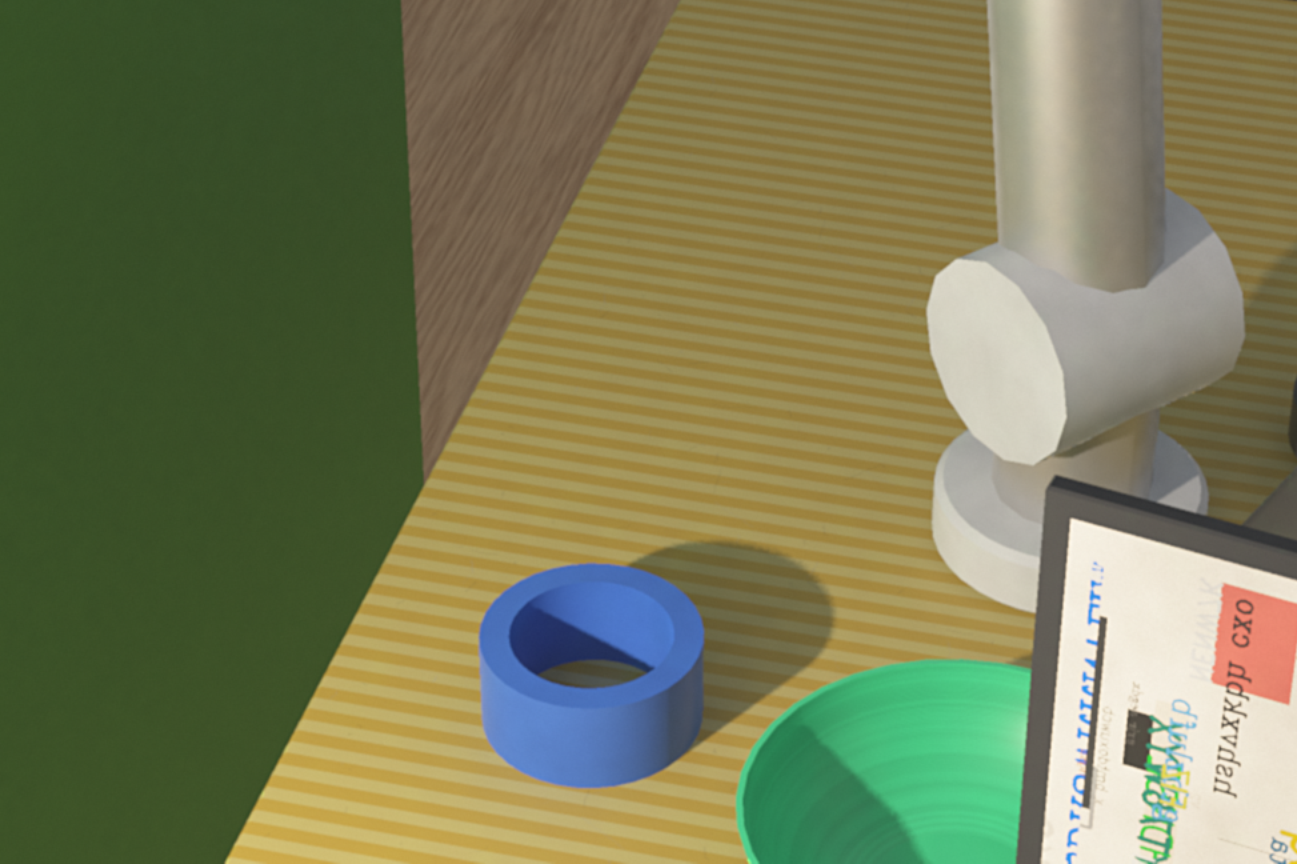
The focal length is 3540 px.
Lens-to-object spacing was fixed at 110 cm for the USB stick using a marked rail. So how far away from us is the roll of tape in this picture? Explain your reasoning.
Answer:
True span ≈ 10.1 cm
Edge pixels: (480, 675), (703, 675)
Apparent span = 703 − 480 = 223 px
Distance = focal length × true span ÷ apparent span = 3540 × 10.1 ÷ 223 = 160.3 cm
